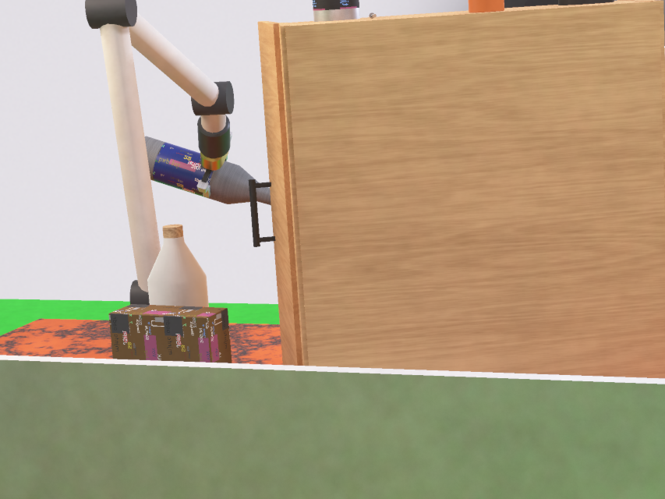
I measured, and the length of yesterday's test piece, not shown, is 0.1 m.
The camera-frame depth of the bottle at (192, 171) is 2.66 m.
